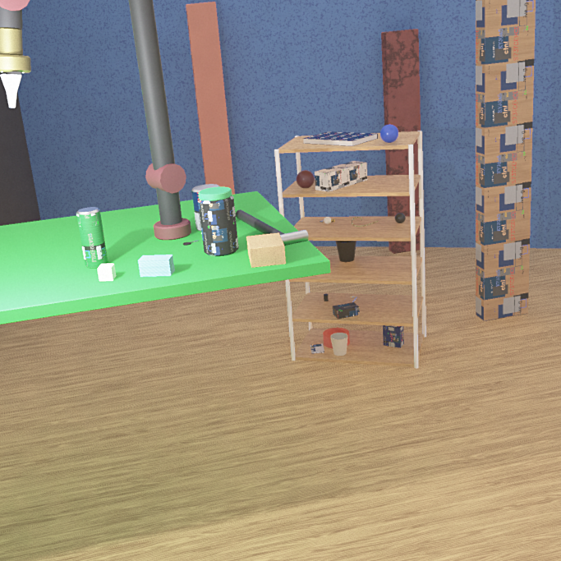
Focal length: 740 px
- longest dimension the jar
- About 0.16 m.
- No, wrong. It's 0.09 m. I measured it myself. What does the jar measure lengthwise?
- From what you told me, 0.09 m.
